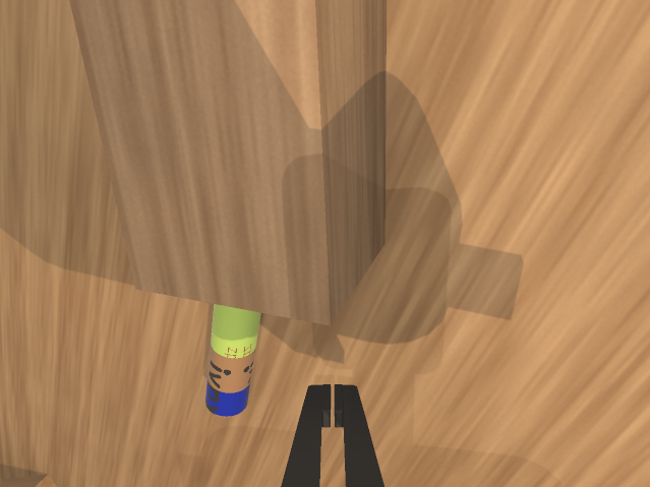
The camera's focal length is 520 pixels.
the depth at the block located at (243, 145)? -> 3.7 inches
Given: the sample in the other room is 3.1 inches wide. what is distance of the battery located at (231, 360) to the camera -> 6.2 inches
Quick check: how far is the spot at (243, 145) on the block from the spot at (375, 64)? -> 1.5 inches
